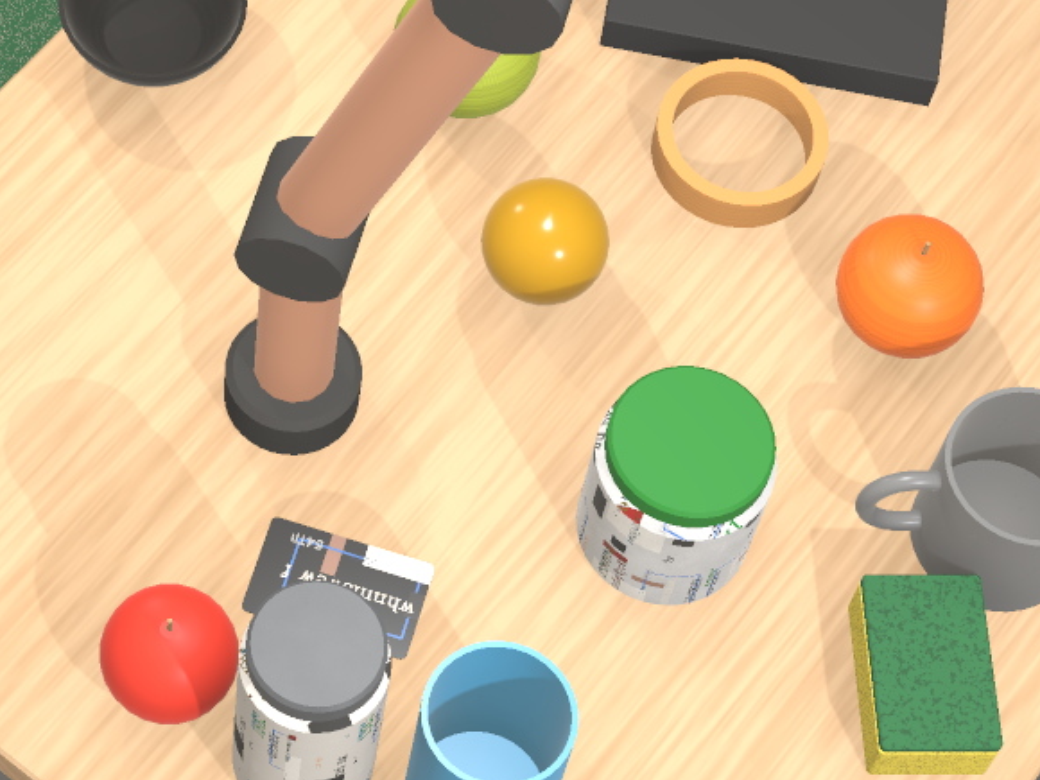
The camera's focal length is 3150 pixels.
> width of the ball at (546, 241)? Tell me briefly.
roughly 0.07 meters
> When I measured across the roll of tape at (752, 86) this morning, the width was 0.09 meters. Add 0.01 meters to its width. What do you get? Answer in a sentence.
Going by the figure you gave, it's 0.1 meters.
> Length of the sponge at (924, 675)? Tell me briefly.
0.1 meters.
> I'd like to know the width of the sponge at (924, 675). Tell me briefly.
0.06 meters wide.
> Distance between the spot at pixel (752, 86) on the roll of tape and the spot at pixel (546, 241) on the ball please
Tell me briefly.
Straight line: 0.18 meters.
